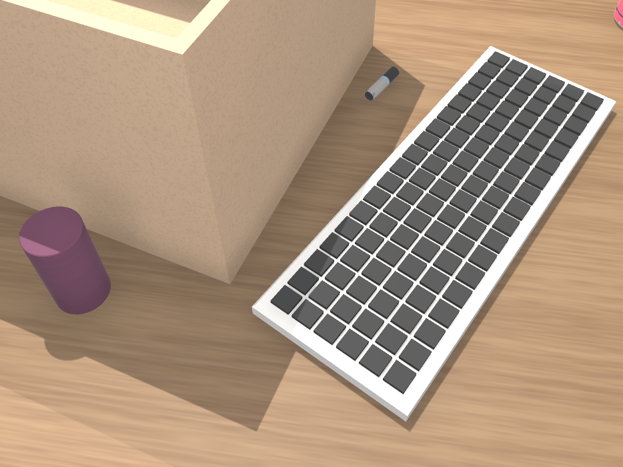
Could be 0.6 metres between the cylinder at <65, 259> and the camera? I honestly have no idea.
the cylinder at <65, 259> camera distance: 0.432 metres
